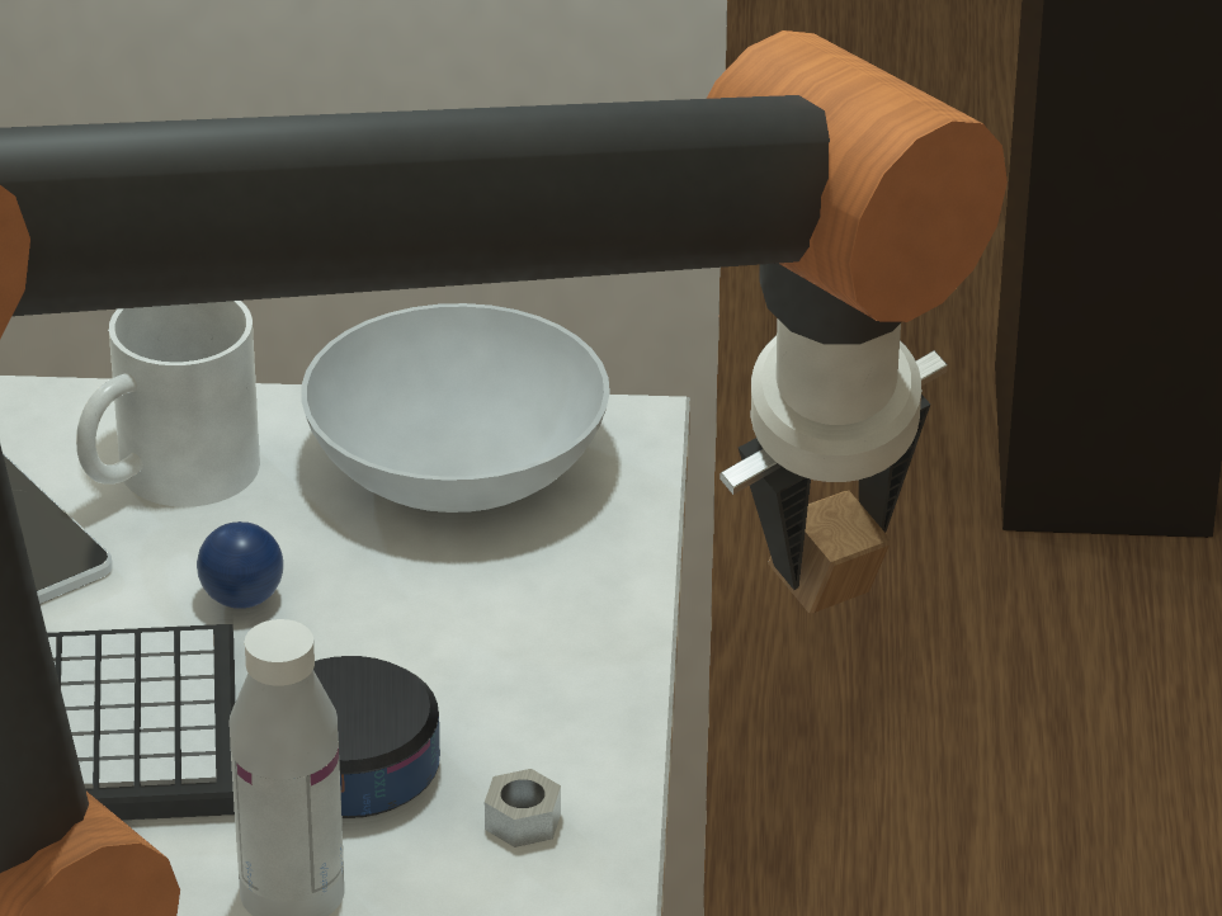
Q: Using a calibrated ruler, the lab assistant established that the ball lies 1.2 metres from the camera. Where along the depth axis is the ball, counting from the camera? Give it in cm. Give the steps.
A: Distance ~ 120.0 cm (from the question)
So the depth is 120.0 cm.
